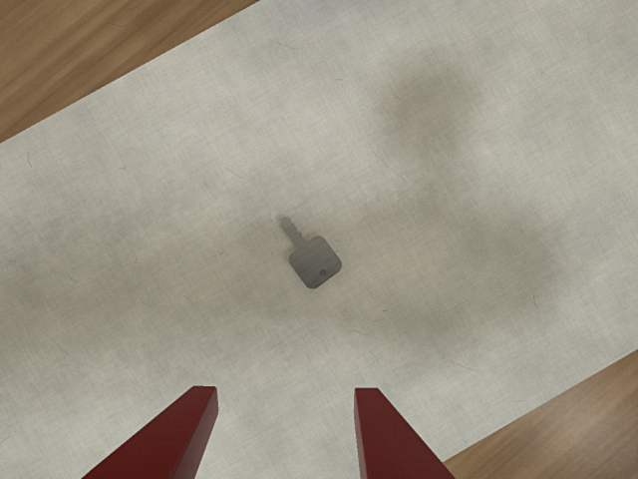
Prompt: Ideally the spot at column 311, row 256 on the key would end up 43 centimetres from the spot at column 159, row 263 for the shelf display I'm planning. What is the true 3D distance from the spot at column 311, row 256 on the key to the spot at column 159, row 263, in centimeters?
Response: About 8.8 centimetres

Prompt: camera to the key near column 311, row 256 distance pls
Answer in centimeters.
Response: About 20.2 centimetres

